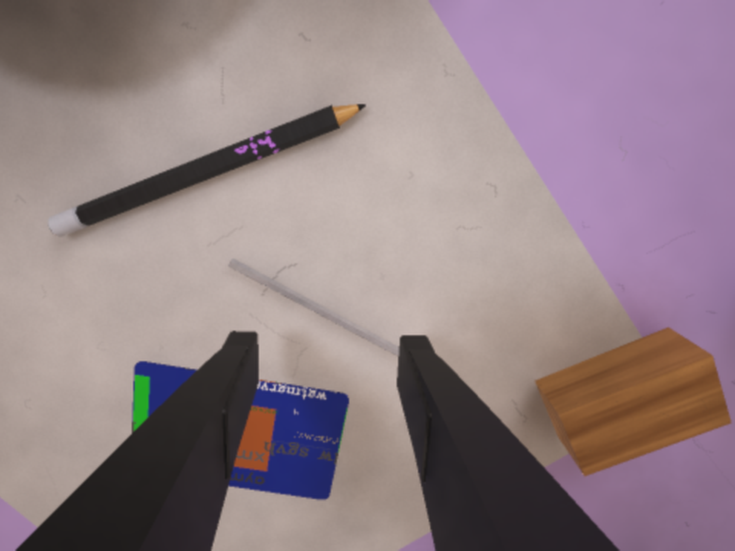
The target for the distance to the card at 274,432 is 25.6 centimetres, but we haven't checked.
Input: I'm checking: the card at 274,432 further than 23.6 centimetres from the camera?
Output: no
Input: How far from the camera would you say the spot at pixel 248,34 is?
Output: 14.4 centimetres
